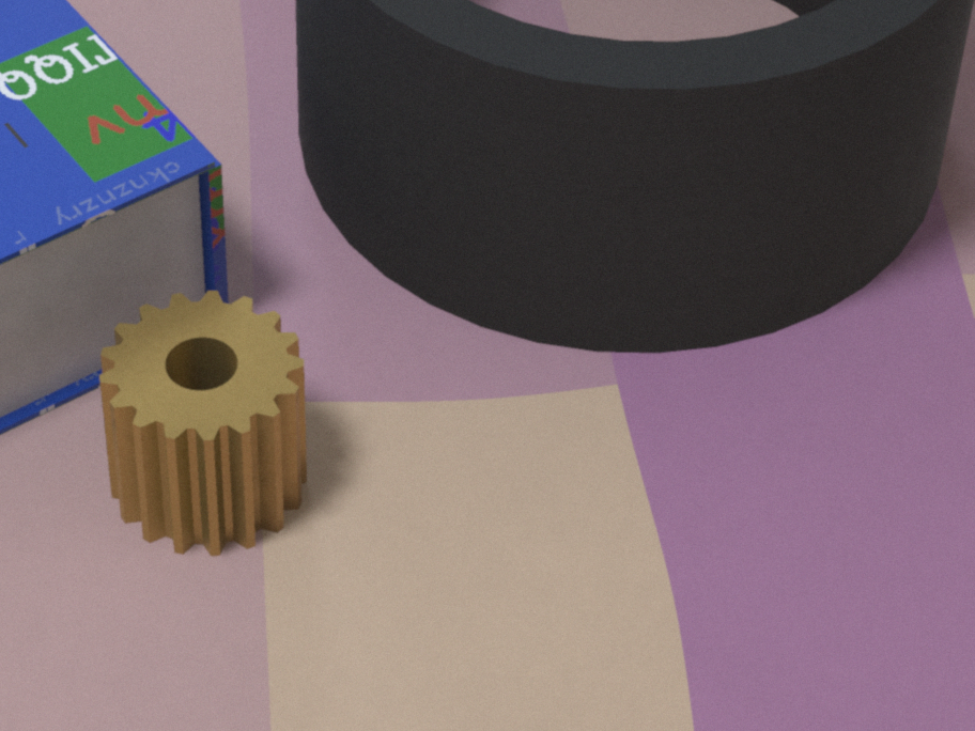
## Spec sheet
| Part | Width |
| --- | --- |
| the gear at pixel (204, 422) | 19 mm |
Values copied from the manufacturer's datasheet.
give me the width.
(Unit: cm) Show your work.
True span ≈ 1.9 cm (your figure)
There's nothing to calculate: the width is 1.9 cm.
